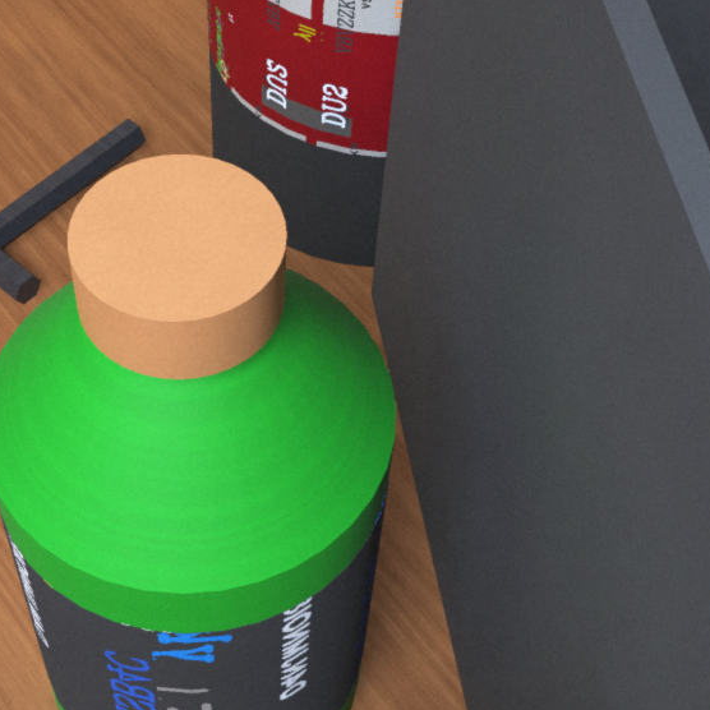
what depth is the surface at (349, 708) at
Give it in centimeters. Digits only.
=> 30
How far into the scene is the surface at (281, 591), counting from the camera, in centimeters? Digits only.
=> 22
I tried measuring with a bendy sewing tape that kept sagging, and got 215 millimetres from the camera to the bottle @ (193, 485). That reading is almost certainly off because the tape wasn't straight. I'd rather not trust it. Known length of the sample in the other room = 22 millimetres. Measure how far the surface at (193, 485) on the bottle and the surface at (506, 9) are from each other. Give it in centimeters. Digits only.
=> 8.5
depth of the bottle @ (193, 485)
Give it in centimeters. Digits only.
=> 20.7
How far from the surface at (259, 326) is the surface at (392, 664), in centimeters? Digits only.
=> 13.4
